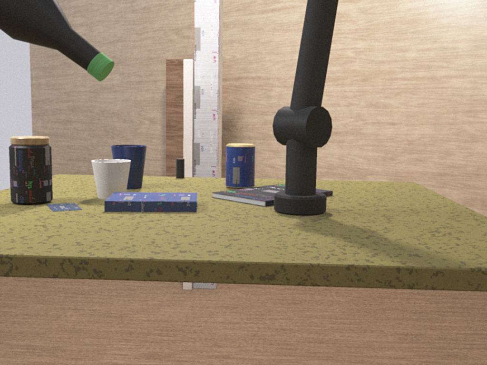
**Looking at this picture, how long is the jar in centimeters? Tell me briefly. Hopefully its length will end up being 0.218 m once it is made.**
Looks like 13.5 cm.

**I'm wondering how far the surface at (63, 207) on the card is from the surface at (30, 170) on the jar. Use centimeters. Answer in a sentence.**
The distance is about 9.9 cm.

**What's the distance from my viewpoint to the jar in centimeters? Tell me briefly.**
Close to 108.9 cm.

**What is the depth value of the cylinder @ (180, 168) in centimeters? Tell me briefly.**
158.4 cm or so.

